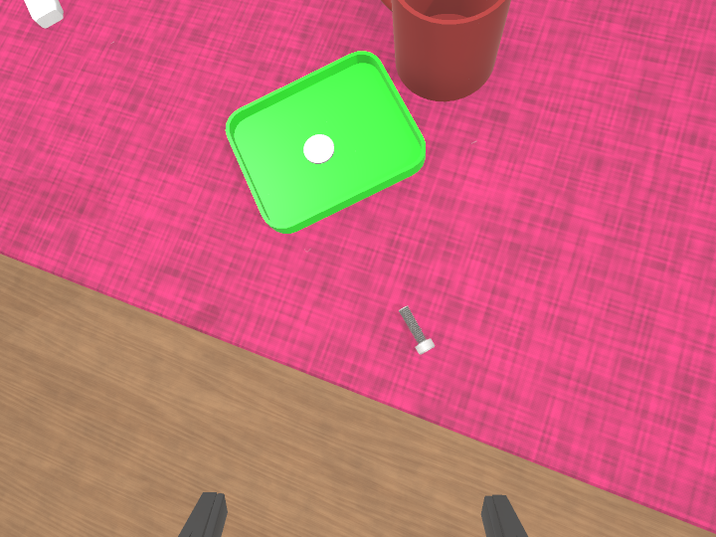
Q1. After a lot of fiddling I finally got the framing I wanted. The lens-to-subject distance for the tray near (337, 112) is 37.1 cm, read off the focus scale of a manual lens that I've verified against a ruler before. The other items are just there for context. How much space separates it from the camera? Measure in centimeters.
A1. 37.1

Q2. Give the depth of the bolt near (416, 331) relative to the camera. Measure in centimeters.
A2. 32.3

